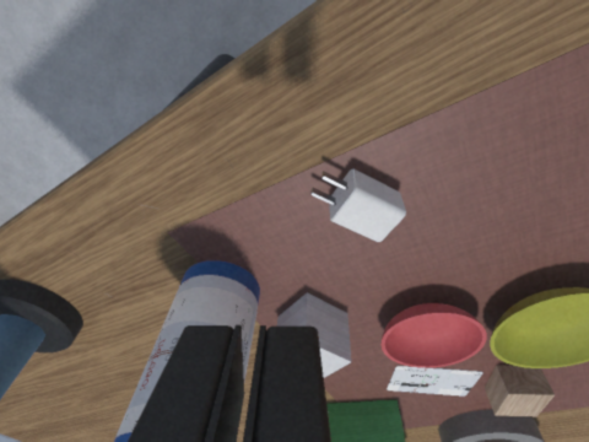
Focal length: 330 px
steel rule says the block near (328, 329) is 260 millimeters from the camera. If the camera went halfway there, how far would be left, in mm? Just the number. 130
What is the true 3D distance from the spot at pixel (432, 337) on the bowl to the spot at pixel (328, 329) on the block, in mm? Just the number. 103
